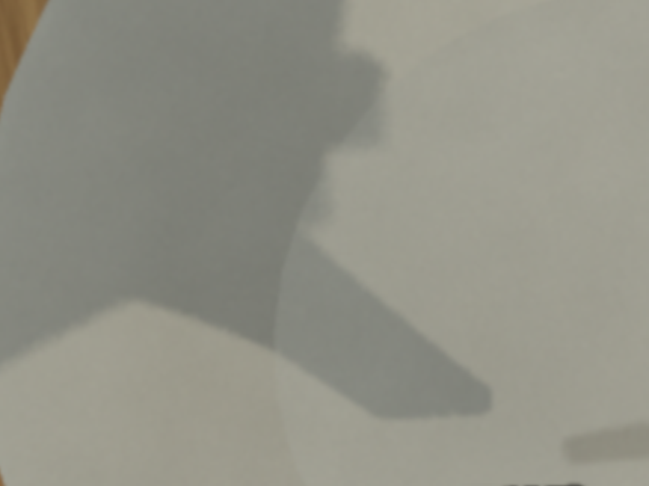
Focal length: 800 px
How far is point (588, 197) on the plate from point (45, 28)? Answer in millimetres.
80 millimetres

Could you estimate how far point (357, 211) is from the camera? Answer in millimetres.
117 millimetres

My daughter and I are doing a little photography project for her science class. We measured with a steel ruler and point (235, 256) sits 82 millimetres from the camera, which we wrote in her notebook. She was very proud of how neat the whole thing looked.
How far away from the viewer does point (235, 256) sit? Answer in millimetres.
82 millimetres

